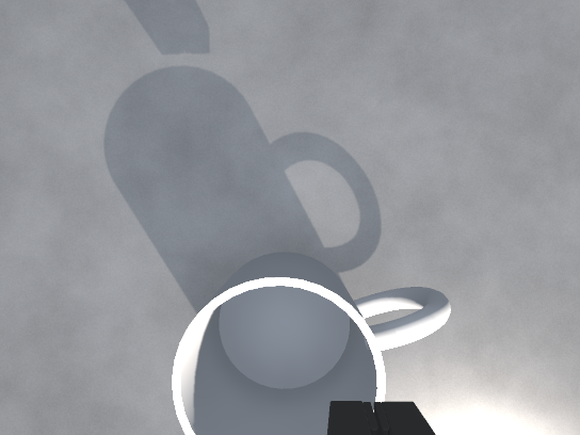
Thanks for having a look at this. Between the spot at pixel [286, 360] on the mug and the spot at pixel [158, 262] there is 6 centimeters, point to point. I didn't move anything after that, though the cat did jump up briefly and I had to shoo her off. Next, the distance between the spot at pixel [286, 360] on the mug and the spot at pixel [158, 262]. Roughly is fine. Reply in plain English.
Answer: I'll go with the given 6 centimeters.
